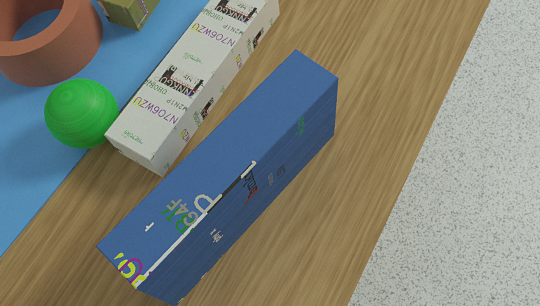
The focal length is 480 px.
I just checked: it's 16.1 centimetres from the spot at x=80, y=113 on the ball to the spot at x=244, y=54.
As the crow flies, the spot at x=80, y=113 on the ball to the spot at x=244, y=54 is 16.1 centimetres.
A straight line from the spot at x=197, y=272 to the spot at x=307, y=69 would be 17.7 centimetres long.
